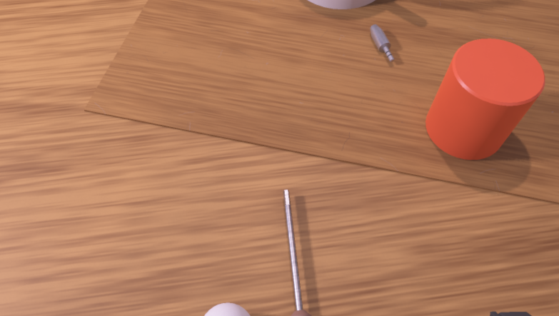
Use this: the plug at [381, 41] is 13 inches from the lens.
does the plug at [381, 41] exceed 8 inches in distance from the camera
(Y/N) Y
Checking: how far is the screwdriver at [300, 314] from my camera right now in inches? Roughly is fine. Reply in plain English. 9 inches.
